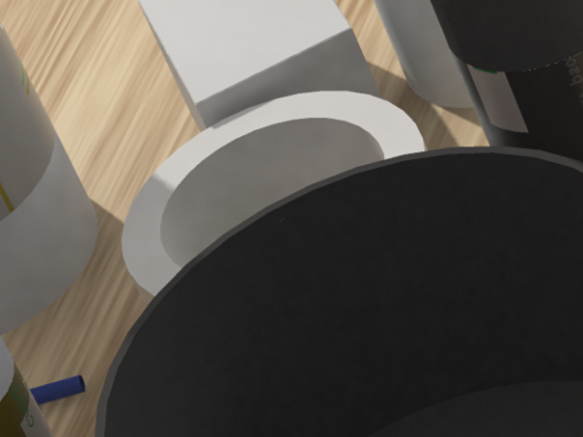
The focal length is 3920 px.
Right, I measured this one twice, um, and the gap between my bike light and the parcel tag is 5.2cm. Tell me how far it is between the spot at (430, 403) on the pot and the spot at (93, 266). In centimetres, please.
17 cm.
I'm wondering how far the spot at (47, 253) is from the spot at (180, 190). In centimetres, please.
7 cm.
